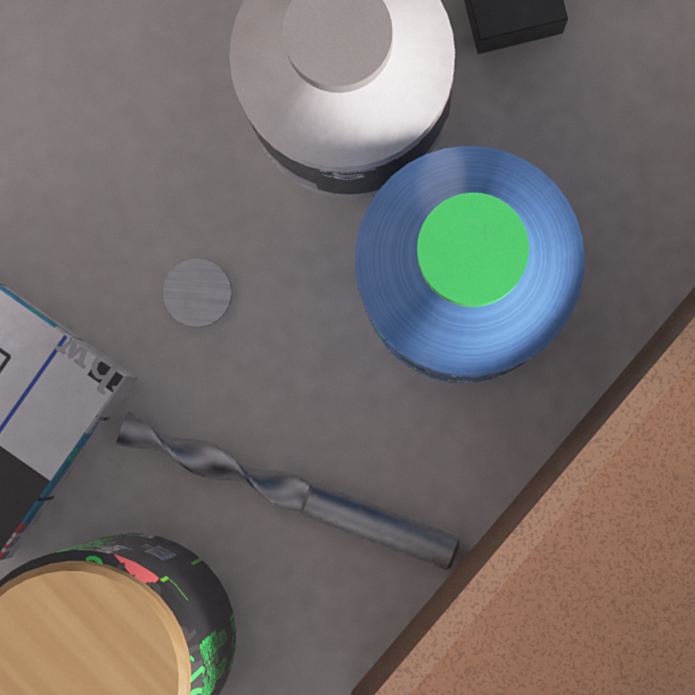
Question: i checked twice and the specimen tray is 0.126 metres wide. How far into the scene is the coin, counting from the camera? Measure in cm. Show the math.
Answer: Actual size ≈ 2.2 cm
Opposite edges: (172, 317), (220, 269)
Apparent size = √((220 - 172)² + (317 - 269)²) = 68 px
Focal length ≈ 2470 px
Depth = focal length · actual size / apparent size = 2470 · 2.2 / 68 = 79.9 cm
